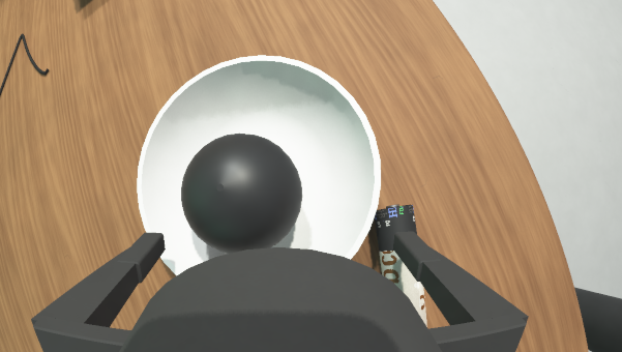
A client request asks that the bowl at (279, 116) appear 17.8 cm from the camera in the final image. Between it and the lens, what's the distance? 19 cm.
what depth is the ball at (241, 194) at 12.9 cm.
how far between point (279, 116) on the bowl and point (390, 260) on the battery 9.8 cm.
